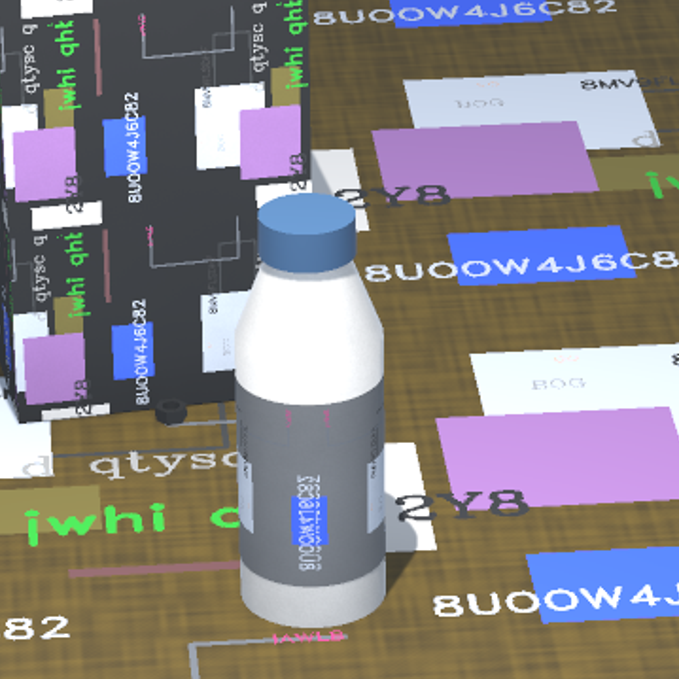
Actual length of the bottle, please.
0.14 metres
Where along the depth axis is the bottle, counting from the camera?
1.35 metres
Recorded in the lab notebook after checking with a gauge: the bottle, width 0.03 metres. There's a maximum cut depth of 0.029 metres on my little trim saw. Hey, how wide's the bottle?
0.03 metres
